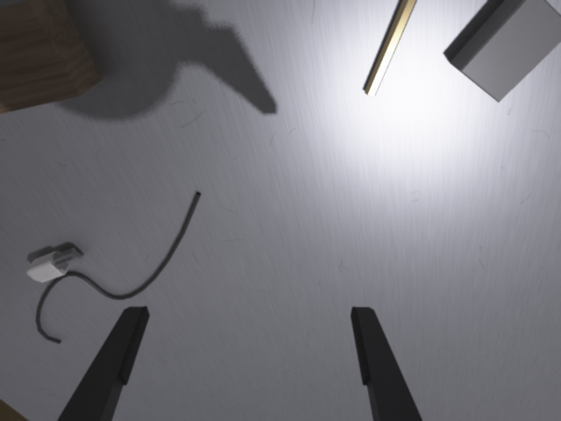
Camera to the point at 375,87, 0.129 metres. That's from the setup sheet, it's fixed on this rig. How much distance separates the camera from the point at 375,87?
0.129 metres
